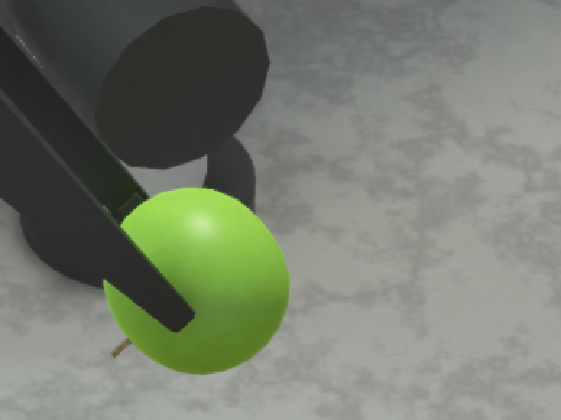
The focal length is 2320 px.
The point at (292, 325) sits 128.1 cm from the camera.
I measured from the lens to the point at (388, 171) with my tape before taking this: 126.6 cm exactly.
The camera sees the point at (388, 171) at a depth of 126.6 cm.
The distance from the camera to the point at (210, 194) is 73.9 cm.
